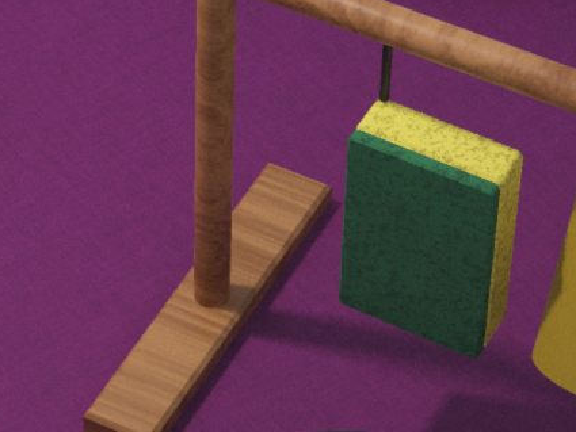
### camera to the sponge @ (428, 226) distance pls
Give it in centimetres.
119.1 cm

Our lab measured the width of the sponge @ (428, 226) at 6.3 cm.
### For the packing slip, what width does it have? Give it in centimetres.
6.3 cm

